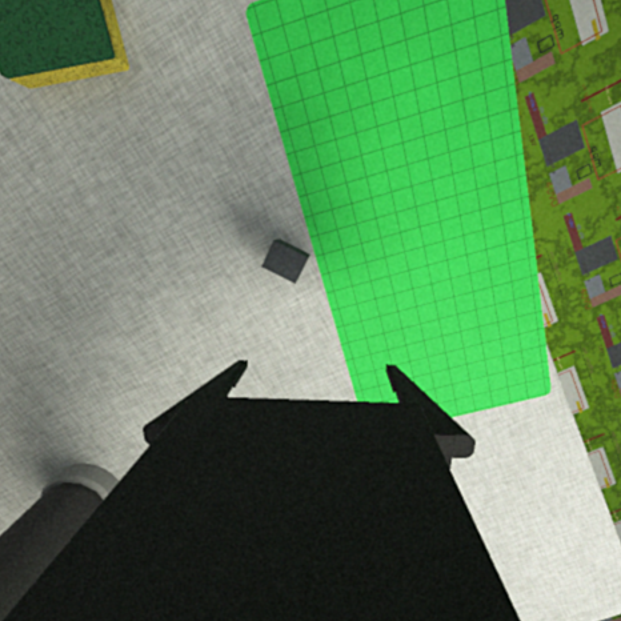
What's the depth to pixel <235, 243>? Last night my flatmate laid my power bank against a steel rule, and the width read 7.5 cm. 28.8 cm.
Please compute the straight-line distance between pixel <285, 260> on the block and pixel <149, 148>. Roughly 17.1 cm in a straight line.
